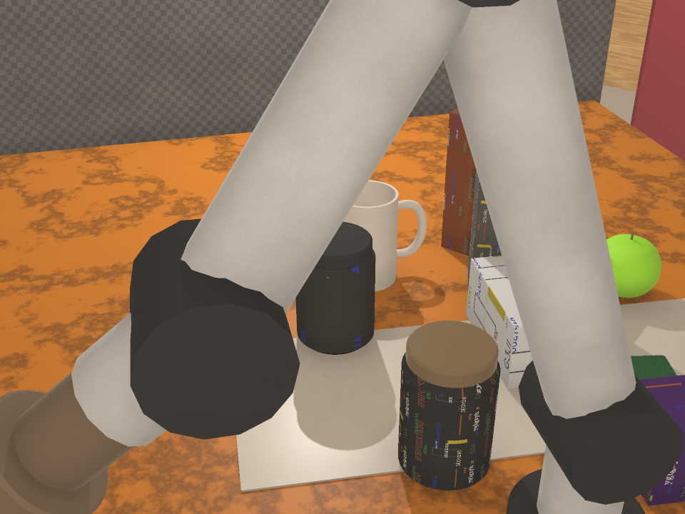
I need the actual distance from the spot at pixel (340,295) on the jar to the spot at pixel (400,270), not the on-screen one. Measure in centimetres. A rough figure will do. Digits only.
20

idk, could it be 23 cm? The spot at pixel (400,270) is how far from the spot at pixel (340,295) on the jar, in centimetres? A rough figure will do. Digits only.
20

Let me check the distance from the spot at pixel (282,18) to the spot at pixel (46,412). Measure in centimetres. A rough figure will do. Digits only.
96

